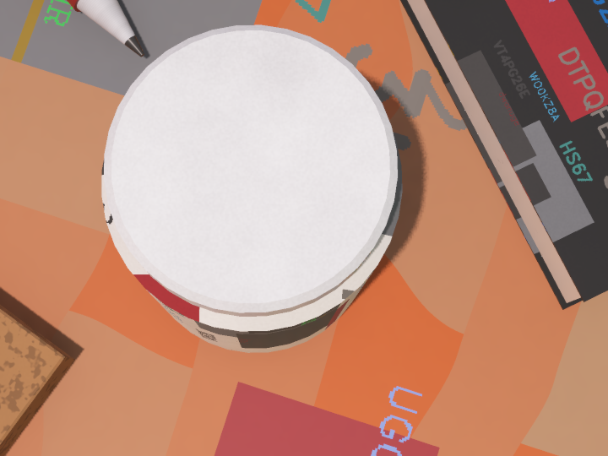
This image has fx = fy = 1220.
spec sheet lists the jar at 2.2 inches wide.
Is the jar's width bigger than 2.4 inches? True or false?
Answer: false
